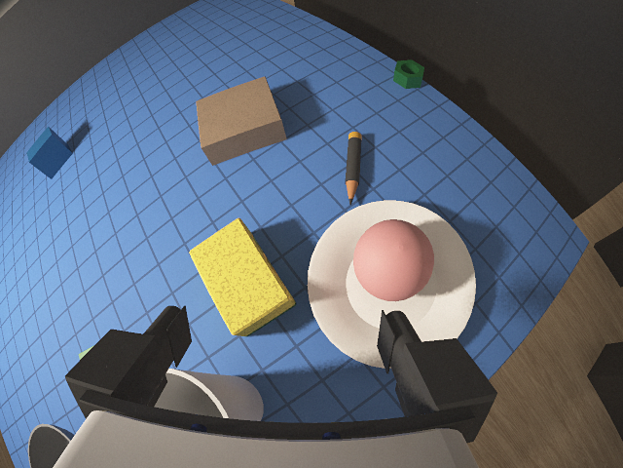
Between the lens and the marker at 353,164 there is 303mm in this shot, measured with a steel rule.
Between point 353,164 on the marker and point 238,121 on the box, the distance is 136mm.
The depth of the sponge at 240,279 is 246mm.
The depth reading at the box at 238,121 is 313mm.
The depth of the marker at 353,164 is 303mm.
